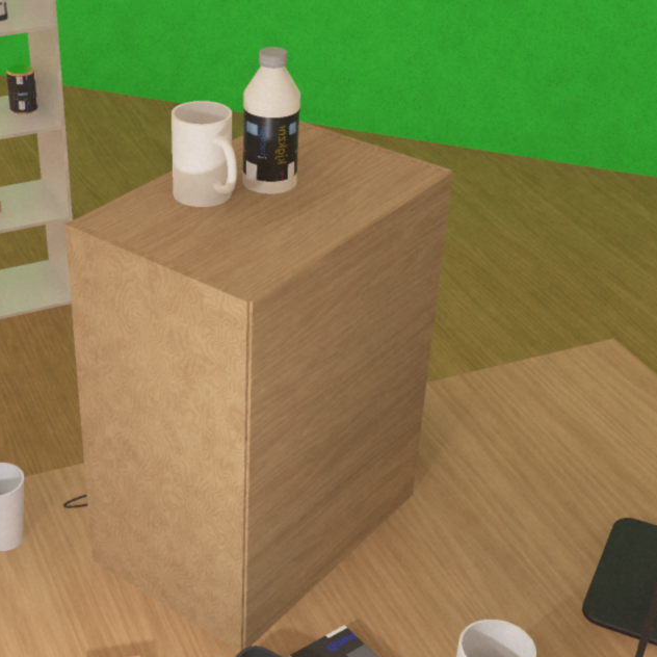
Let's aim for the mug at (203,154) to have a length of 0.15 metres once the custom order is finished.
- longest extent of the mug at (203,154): 0.12 metres
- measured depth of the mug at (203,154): 1.33 metres
